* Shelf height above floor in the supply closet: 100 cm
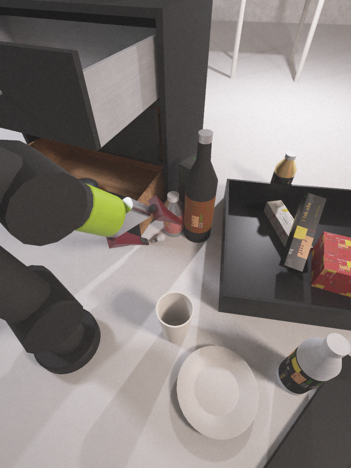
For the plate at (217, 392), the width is 15 cm.
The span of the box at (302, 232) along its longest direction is 19 cm.
